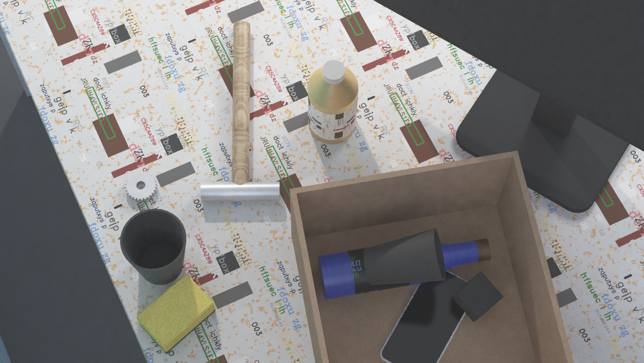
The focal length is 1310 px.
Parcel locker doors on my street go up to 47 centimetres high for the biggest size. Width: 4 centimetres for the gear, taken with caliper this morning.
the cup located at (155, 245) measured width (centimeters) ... 9
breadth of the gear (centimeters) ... 4
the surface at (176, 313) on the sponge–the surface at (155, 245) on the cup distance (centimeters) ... 11
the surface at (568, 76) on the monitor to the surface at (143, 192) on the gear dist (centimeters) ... 55
